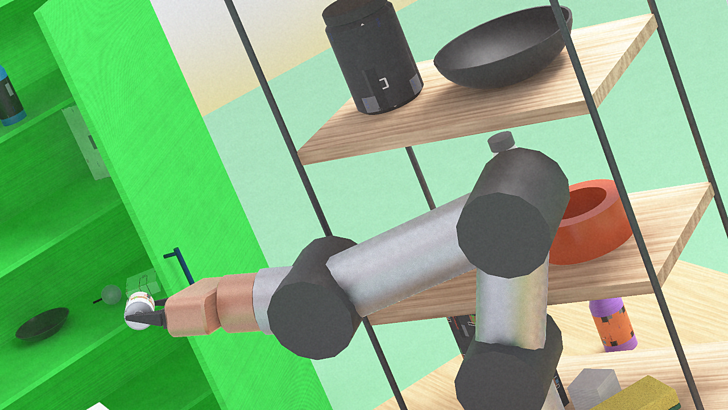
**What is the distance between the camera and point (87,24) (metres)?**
around 3.23m

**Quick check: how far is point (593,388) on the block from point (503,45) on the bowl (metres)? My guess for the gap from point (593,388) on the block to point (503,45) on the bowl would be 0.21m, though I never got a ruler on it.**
around 0.42m

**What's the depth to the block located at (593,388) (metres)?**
around 2.03m

